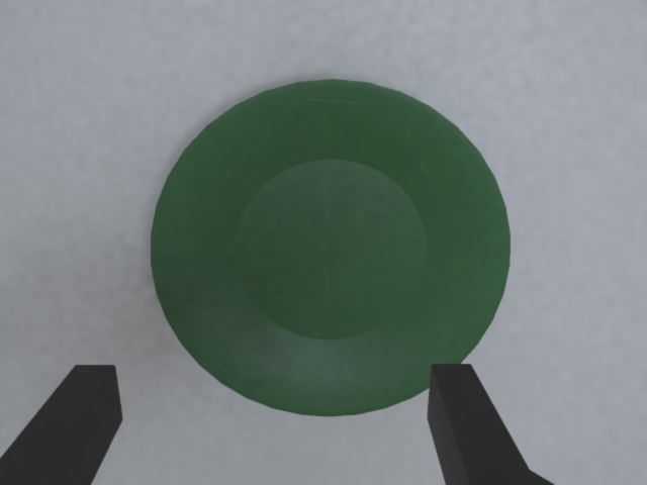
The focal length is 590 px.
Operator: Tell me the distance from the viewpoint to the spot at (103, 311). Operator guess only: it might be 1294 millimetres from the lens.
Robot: approx. 280 millimetres
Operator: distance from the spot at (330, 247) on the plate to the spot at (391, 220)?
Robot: approx. 30 millimetres
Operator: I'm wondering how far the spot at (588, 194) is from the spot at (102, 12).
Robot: approx. 222 millimetres
